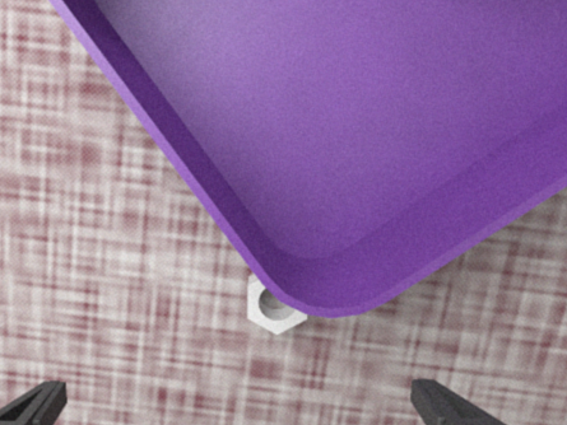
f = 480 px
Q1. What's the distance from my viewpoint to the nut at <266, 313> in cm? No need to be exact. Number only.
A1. 21

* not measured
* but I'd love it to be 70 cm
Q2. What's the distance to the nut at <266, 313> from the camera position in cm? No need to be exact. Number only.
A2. 21

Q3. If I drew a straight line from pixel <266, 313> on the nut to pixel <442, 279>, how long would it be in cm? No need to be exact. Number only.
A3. 8

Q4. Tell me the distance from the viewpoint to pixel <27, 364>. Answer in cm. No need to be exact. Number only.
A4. 22

